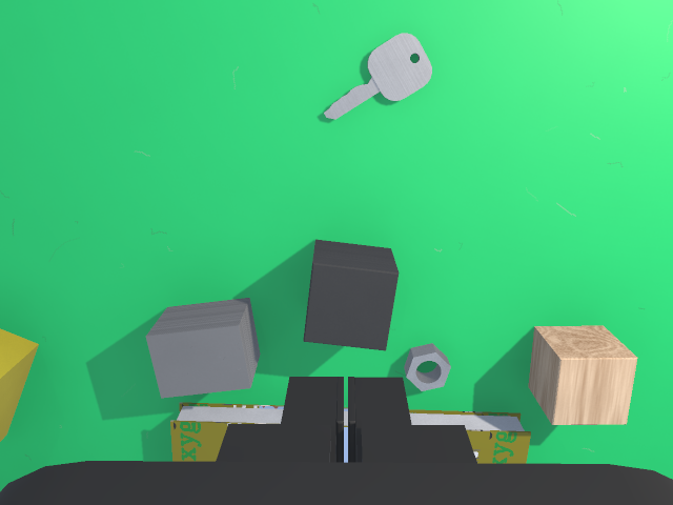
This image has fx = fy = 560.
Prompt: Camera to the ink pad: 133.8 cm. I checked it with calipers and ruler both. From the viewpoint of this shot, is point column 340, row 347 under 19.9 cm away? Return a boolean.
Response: False

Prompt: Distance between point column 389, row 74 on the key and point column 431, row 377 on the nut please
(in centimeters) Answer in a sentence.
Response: The direct distance between point column 389, row 74 on the key and point column 431, row 377 on the nut works out to 14.6 cm.

